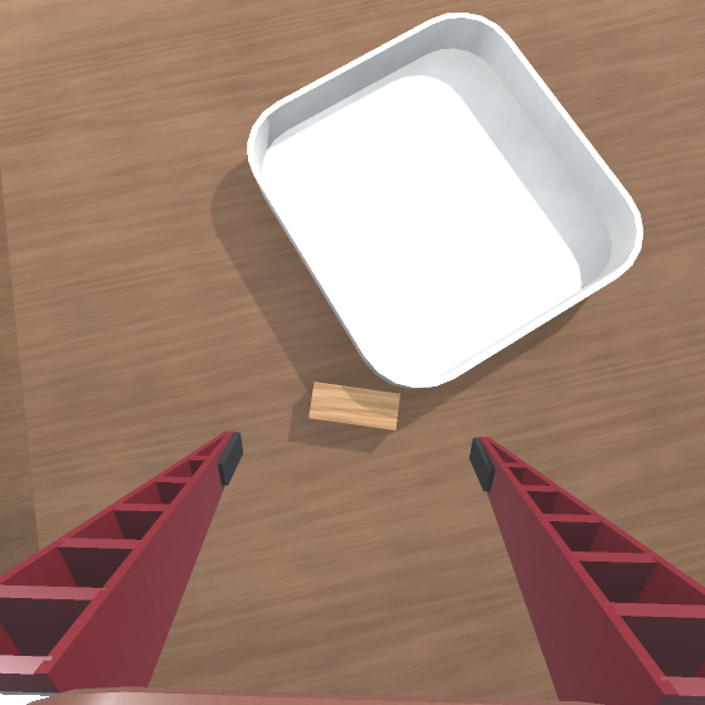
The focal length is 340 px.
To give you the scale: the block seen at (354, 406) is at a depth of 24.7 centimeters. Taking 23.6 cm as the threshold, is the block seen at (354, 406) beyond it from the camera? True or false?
true
